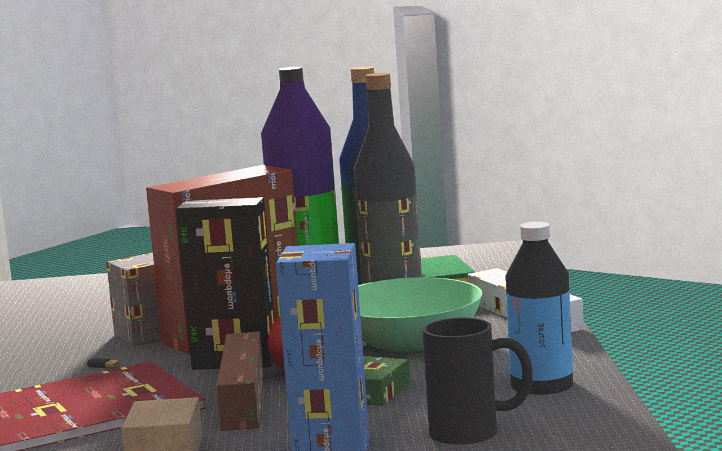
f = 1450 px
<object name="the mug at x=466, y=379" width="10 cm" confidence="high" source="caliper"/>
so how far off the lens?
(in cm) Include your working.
Actual size = 10.0 cm (your figure)
Endpoints: (426, 383), (532, 376)
Size in pixels = √((532 - 426)² + (383 - 376)²) = 106 px
Distance = focal length · actual size / size in pixels = 1450 · 10.0 / 106 = 136.8 cm
